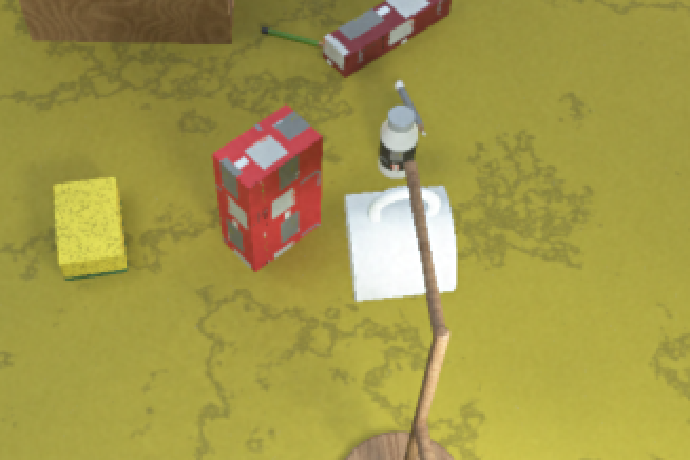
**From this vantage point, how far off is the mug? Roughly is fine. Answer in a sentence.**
The camera is separated from the mug by 33 inches.

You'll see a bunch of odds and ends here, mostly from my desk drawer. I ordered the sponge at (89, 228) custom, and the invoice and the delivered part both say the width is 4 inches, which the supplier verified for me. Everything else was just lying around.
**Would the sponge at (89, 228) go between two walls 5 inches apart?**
Yep.

